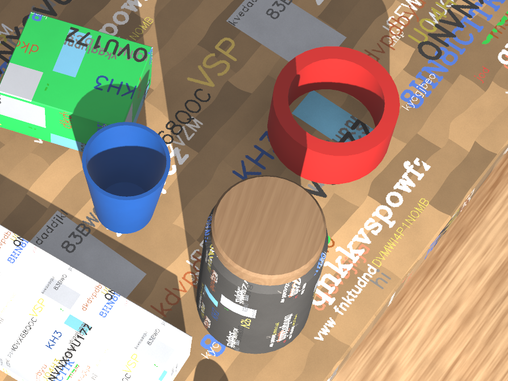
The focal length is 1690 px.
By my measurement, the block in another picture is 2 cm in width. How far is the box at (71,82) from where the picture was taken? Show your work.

Real size ~ 11.2 cm
Edge pixels: (7, 66), (141, 106)
Apparent size = sqrt((141 - 7)**2 + (106 - 66)**2) = 140 px
Distance = focal length * real size / apparent size = 1690 * 11.2 / 140 = 135.2 cm
